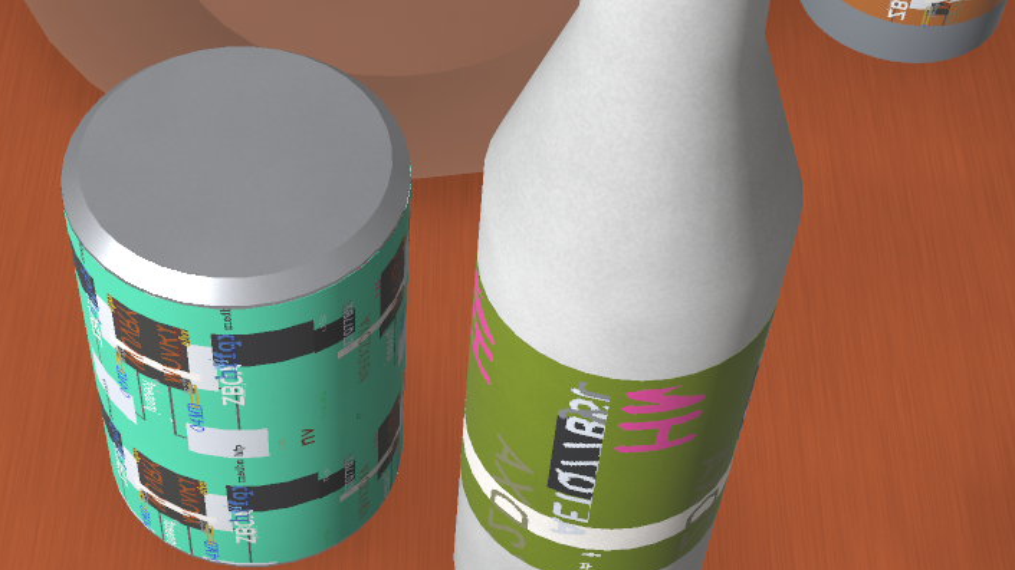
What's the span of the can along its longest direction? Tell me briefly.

The true length of the can, not its pixel size, is 12 cm.

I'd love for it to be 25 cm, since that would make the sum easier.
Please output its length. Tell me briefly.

The longest visible dimension of the can is 12 cm.

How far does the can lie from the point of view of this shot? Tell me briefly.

The range from the camera to the can is 38 cm.

